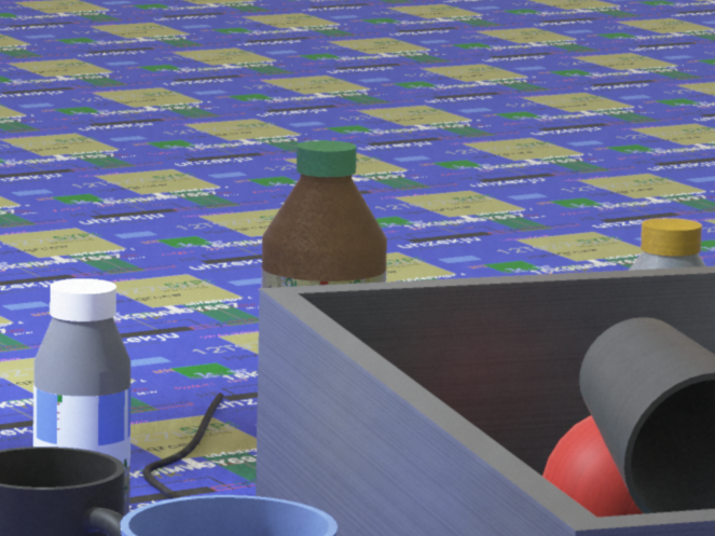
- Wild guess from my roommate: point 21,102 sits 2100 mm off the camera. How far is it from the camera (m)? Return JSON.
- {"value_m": 2.84}
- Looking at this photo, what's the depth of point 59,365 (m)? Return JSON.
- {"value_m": 1.7}
